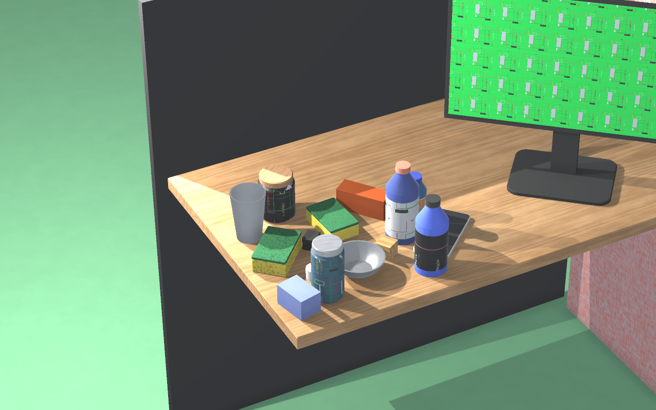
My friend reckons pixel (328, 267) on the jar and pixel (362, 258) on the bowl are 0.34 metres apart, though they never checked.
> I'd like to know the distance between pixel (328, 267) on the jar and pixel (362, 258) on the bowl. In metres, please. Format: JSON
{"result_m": 0.18}
